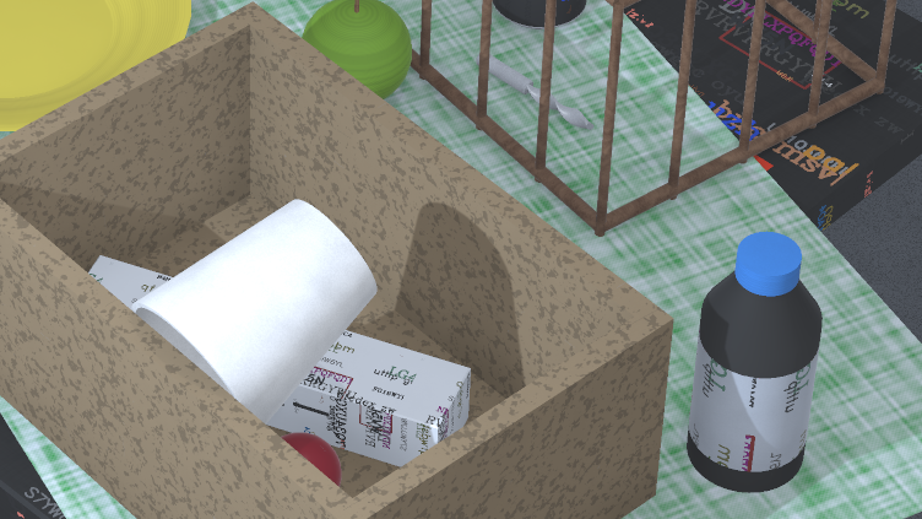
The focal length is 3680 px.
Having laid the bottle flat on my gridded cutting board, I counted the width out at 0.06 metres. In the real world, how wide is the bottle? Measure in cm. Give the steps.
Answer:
Physical span = 6.0 cm (as stated)
So the width is 6.0 cm.
